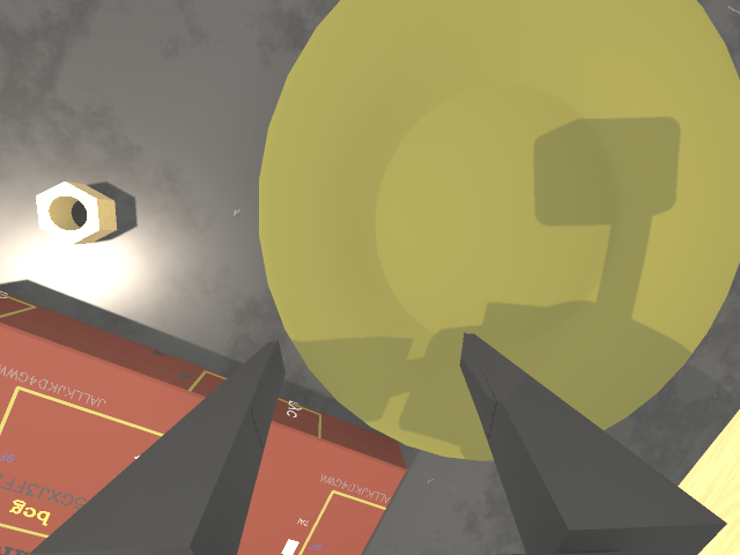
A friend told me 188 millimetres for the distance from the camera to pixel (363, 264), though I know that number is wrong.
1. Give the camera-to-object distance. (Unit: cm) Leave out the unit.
13.4
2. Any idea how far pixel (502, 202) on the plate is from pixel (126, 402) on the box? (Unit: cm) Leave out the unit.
16.9
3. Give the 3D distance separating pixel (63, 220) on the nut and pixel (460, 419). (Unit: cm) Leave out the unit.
17.6
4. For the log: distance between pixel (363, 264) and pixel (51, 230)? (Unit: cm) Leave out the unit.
11.3
